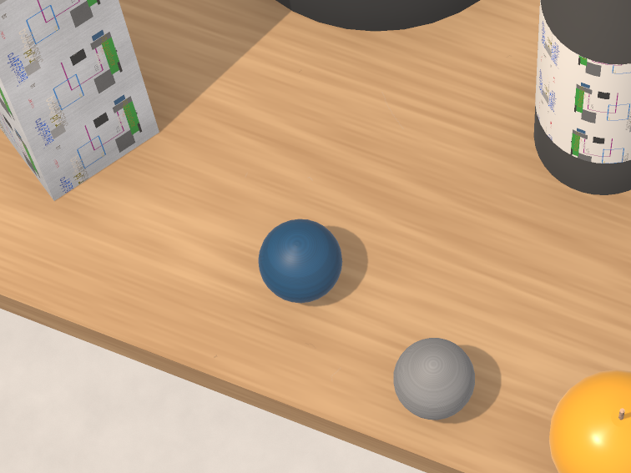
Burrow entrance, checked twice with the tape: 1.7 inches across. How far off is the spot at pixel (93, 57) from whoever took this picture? approximately 42.7 inches
